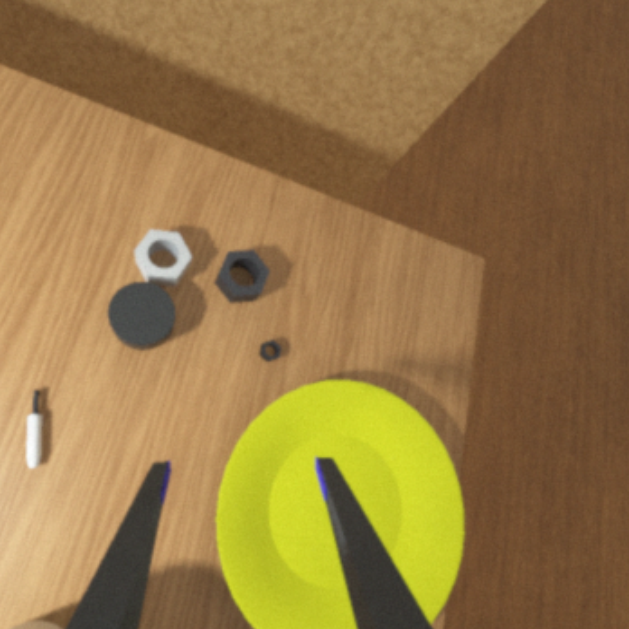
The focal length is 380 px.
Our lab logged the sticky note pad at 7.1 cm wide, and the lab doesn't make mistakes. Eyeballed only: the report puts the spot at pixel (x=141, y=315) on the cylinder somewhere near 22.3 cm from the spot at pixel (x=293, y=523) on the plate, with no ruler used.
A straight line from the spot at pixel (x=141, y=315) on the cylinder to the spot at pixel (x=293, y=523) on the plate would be 19.9 cm long.
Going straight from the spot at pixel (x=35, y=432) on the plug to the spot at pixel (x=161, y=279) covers 14.4 cm.
